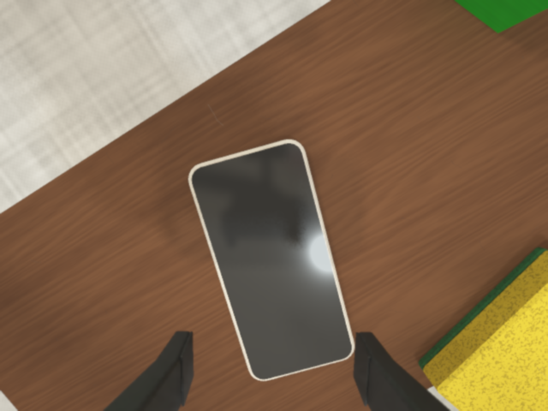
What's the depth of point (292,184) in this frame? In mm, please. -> around 196 mm
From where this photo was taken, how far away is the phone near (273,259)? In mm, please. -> around 203 mm
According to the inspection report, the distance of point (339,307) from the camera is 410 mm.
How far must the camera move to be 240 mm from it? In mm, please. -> 170 mm
